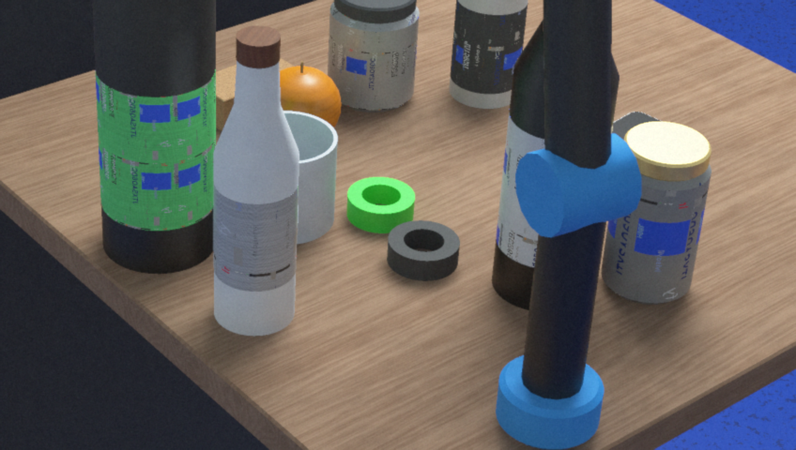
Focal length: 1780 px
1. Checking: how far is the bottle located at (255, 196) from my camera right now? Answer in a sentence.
In camera coordinates, the bottle located at (255, 196) has a depth of 1.24 metres.
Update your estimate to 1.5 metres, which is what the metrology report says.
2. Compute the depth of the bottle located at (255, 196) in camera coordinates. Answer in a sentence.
The camera sees the bottle located at (255, 196) at a depth of 1.5 metres.
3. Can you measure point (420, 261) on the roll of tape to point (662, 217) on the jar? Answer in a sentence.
Going straight from point (420, 261) on the roll of tape to point (662, 217) on the jar covers 0.23 metres.
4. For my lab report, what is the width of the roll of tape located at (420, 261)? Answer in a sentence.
Edge to edge, the roll of tape located at (420, 261) spans 0.07 metres.
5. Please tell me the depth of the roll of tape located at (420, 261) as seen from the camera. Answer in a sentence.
Seen from the camera, the roll of tape located at (420, 261) lies at a depth of 1.65 metres.
